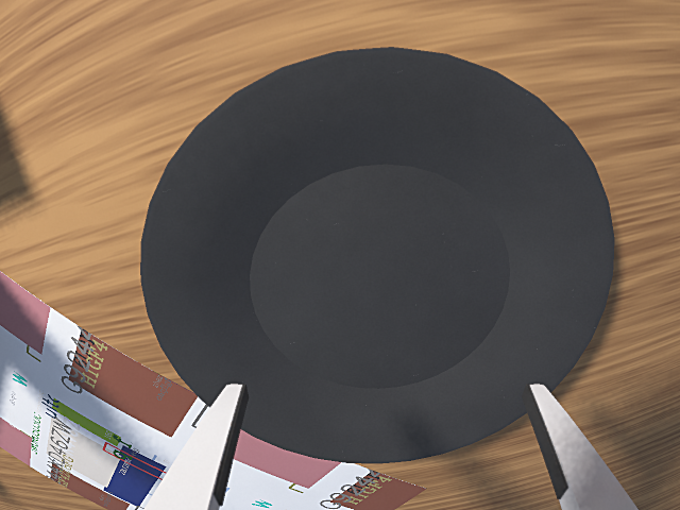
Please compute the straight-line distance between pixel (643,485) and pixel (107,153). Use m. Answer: 0.449 m
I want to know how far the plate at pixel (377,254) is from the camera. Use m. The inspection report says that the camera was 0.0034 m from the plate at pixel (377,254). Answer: About 0.165 m, going by the photo. Is 0.0034 m a typo?
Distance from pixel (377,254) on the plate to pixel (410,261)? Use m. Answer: 0.013 m
